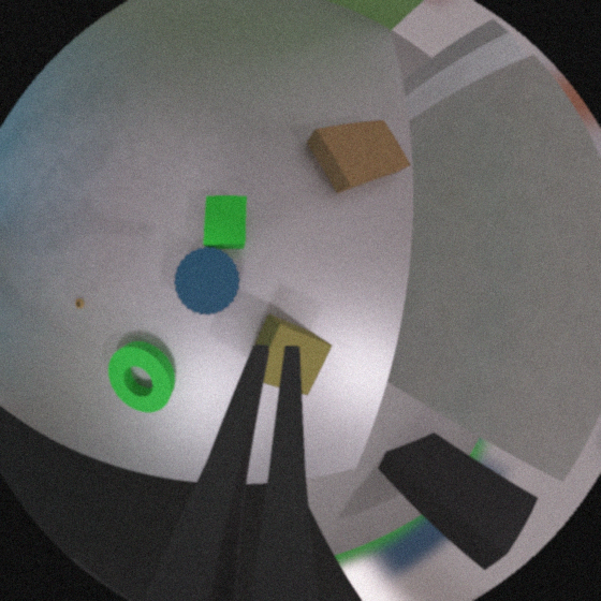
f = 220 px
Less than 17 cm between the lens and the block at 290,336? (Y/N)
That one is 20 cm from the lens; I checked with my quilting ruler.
N
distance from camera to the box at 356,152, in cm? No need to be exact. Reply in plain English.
The range from the camera to the box at 356,152 is 23 cm.
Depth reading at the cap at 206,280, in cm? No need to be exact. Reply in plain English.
The cap at 206,280 sits 20 cm from the camera.
